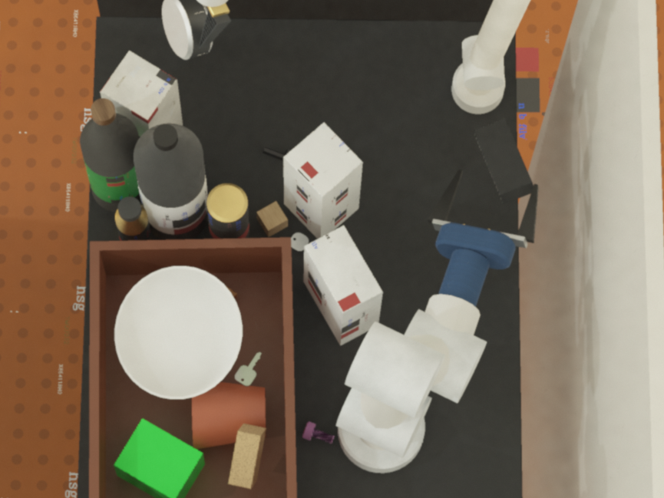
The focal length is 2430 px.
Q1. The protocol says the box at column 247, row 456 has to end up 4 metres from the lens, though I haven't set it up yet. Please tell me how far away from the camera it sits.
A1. 3.07 metres

